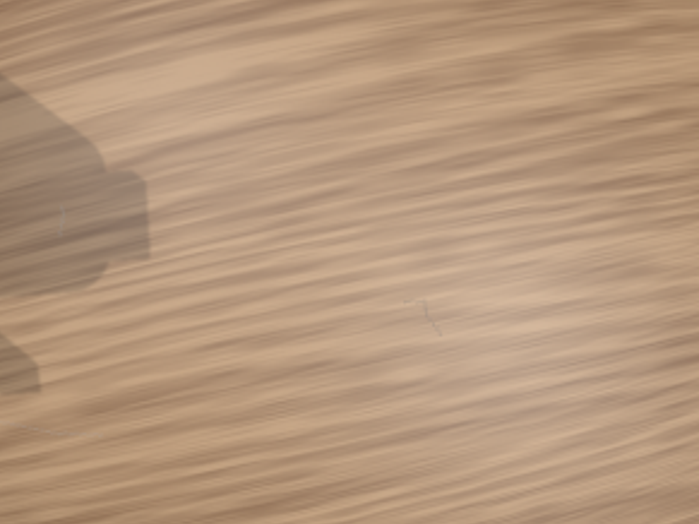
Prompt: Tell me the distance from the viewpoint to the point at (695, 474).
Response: 169mm

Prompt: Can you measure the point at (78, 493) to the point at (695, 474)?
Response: 137mm

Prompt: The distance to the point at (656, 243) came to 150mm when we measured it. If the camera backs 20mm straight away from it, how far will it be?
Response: 170mm

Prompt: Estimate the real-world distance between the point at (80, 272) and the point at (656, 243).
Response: 109mm

